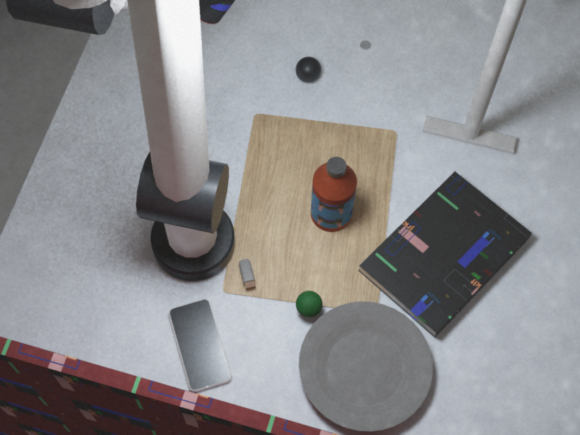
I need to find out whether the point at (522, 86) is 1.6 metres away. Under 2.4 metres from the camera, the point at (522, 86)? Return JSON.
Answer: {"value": true}
